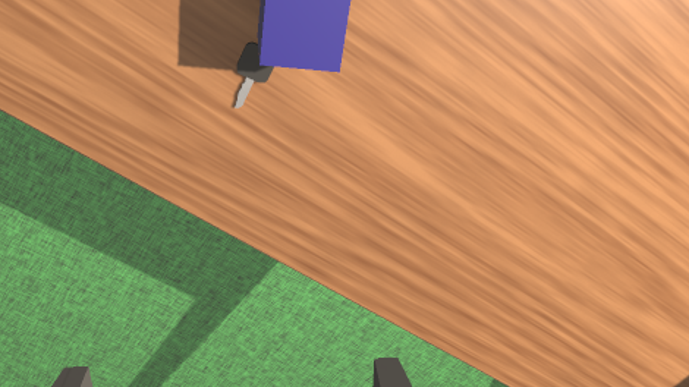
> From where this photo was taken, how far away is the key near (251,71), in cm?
37.9 centimetres
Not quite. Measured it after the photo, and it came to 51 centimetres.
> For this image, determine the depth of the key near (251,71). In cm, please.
51 centimetres
